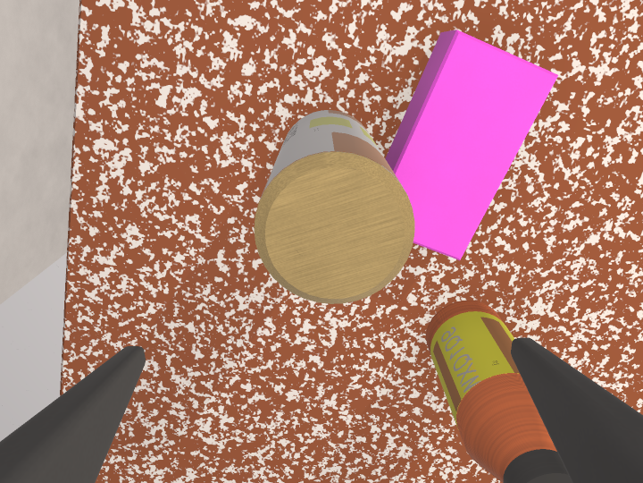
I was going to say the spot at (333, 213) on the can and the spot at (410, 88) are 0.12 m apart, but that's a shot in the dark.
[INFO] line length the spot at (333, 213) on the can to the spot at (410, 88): 0.145 m.
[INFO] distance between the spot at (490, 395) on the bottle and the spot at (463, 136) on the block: 0.126 m.
